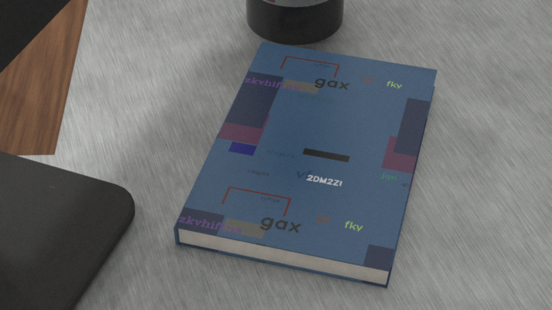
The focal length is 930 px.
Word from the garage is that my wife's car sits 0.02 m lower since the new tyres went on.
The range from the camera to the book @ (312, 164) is 0.677 m.
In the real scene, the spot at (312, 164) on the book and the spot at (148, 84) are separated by 0.178 m, point to point.
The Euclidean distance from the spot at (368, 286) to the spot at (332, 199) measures 0.068 m.
